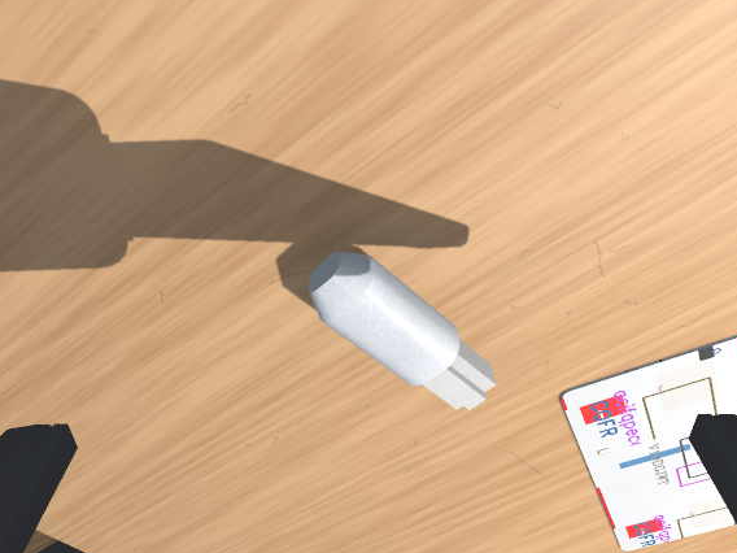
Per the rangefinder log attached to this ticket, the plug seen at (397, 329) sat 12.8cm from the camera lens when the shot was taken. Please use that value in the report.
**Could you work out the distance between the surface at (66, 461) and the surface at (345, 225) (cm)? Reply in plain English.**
I get 6.7cm.

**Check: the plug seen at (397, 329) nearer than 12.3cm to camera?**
no

